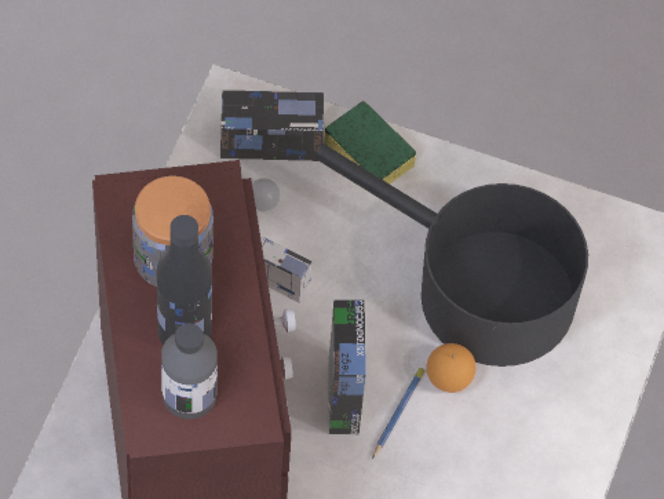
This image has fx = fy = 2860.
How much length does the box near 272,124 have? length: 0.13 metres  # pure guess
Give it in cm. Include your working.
Depth ≈ 366.7 cm
Endpoints: (221, 124), (323, 126)
Span in pixels = √((323 - 221)² + (126 - 124)²) = 102 px
True span = depth × span in pixels / focal length = 366.7 × 102 / 2860 = 13.1 cm
